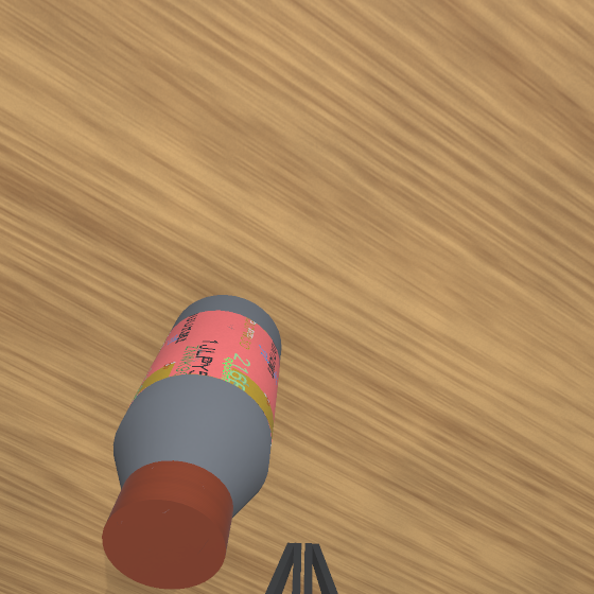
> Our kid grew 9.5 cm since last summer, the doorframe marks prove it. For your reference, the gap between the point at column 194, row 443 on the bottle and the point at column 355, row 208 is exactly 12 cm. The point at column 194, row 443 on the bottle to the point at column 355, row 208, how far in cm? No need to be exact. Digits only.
12
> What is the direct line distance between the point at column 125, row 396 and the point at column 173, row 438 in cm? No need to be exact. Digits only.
12
